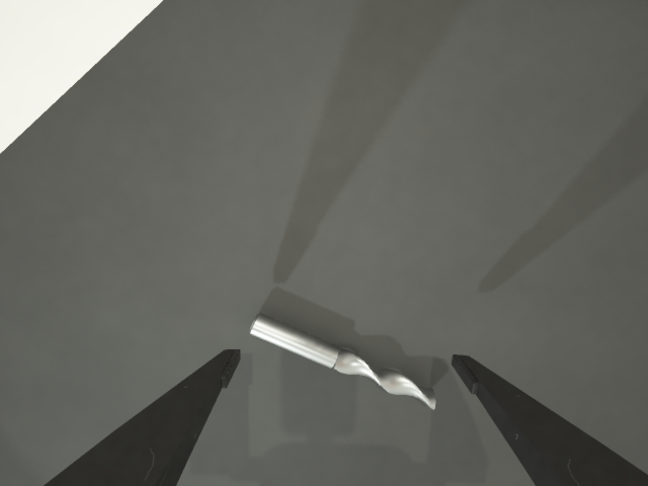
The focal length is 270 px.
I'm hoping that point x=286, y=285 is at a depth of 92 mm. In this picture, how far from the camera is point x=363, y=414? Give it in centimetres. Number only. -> 13.8
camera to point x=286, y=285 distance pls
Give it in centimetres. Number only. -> 12.4
